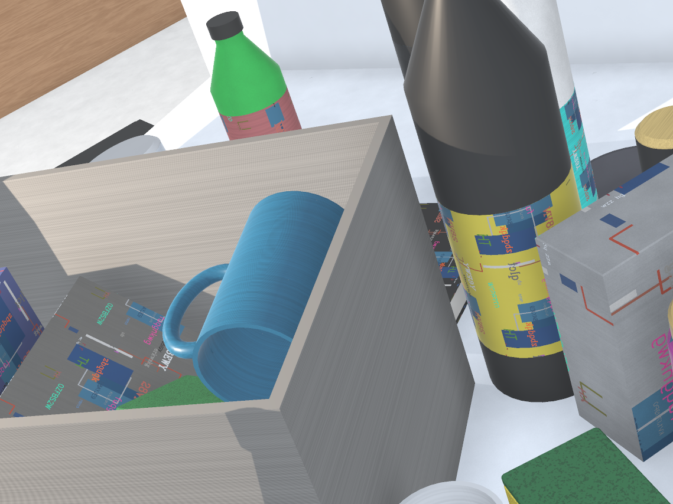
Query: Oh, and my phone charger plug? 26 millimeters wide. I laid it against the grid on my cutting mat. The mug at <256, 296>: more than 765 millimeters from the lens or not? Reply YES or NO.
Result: NO
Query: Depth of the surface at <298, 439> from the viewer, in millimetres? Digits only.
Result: 525
